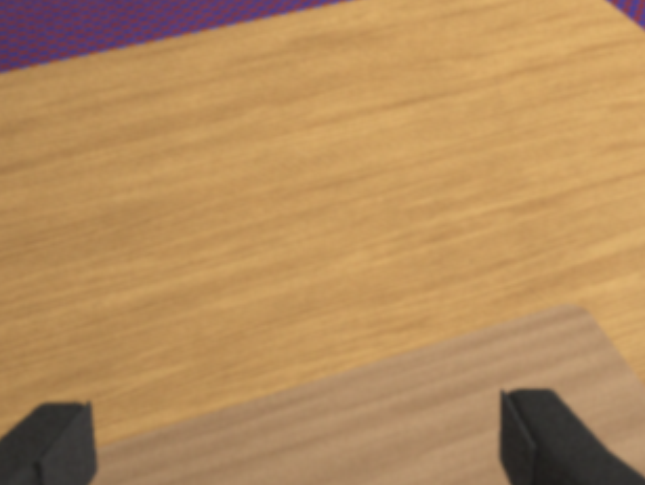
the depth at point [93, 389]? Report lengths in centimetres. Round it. About 35cm
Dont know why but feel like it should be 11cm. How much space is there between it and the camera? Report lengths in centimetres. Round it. About 35cm
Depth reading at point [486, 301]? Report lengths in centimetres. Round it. About 37cm
